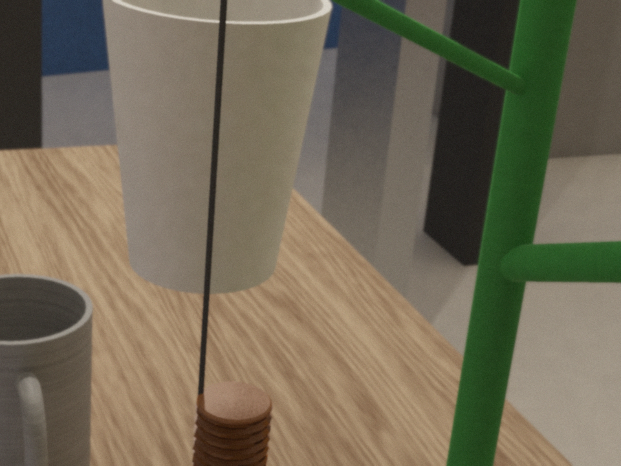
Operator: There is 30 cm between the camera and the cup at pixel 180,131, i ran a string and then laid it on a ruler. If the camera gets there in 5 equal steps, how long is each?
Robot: That comes to 6 cm.
